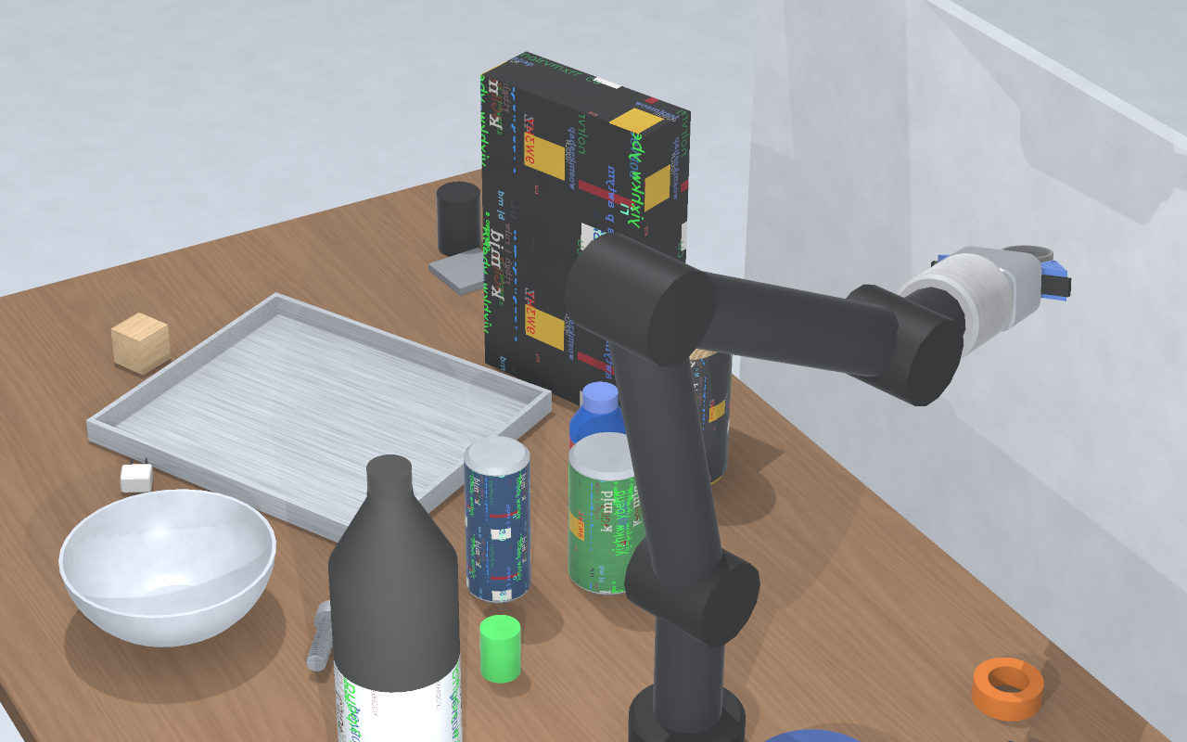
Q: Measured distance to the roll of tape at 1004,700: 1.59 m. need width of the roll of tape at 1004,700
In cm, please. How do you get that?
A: Depth ≈ 159.0 cm (as stated)
Edge pixels: (973, 684), (1042, 694)
Size in pixels = √((1042 − 973)² + (694 − 684)²) = 70 px
Focal length ≈ 2490 px
True size = depth × size in pixels ÷ focal length = 159.0 × 70 ÷ 2490 = 4.5 cm
